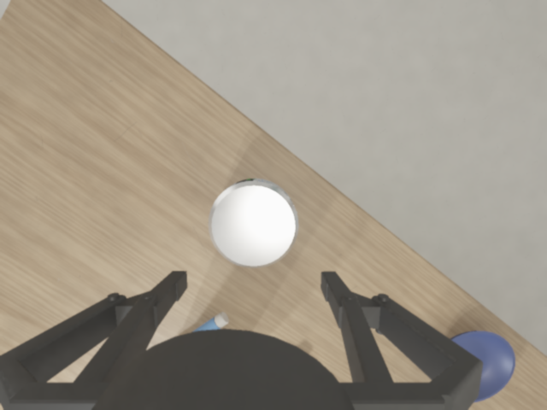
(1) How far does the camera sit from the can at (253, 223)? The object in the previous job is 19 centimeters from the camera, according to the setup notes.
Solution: Depth: 24 centimeters.
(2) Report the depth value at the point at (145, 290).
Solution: That's 28.9 centimeters.
